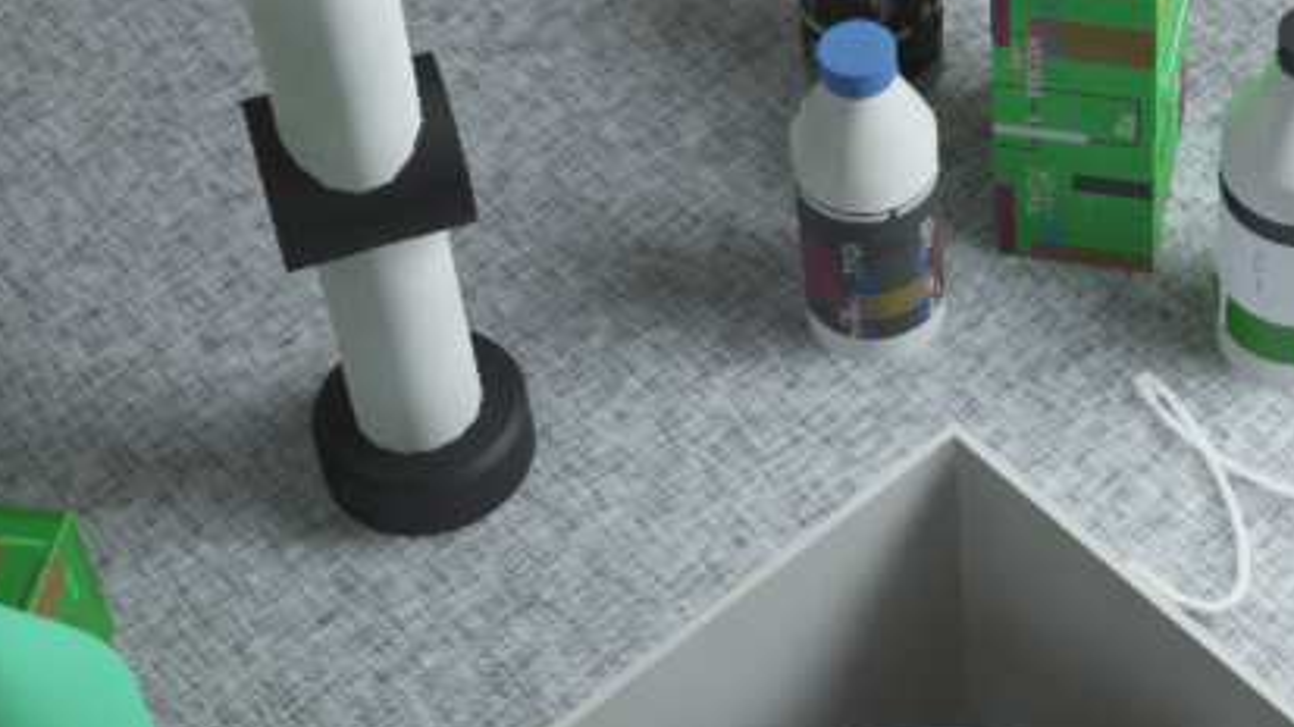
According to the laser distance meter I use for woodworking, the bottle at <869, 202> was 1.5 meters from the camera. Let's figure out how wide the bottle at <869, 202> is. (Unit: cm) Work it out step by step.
Distance = 150.0 cm (from the question)
Edges: (797, 197), (938, 187)
Size in pixels = √((938 − 797)² + (197 − 187)²) = 141 px
Focal length ≈ 3210 px
Actual size = distance × size in pixels / focal length = 150.0 × 141 / 3210 = 6.6 cm
